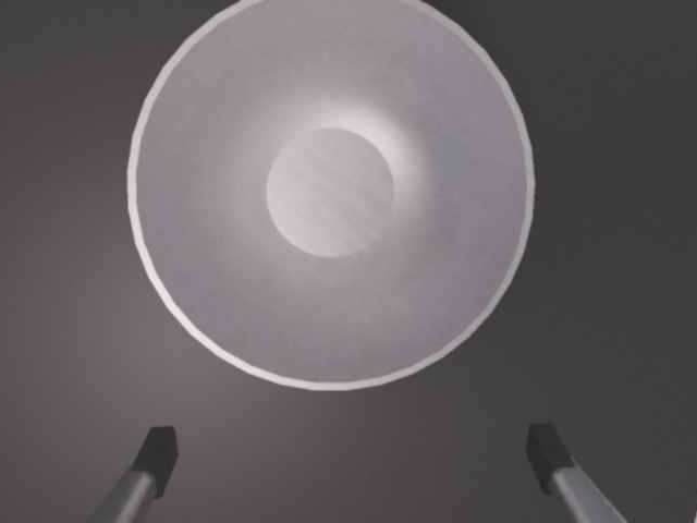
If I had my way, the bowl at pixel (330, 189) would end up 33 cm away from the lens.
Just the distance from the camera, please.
27.4 cm.

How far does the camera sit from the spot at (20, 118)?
26.4 cm.

